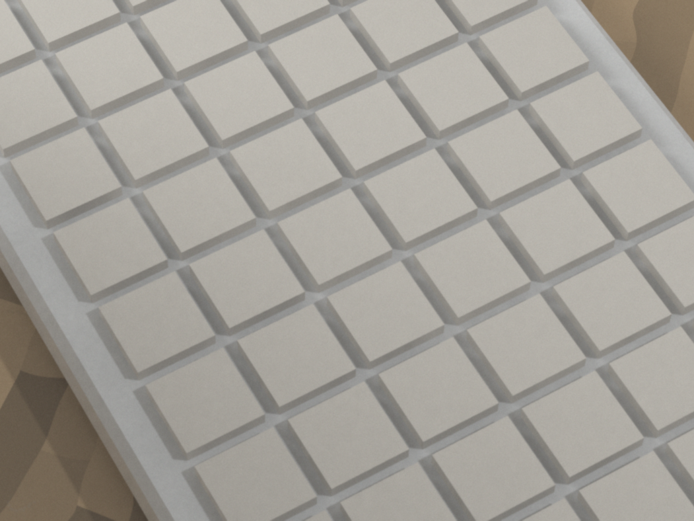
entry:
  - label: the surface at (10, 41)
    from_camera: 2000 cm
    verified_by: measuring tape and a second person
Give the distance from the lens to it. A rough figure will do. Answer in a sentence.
About 46 cm, going by the photo. Is 2000 cm a typo?
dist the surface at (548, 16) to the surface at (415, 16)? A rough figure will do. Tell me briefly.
Estimated: 3 cm.
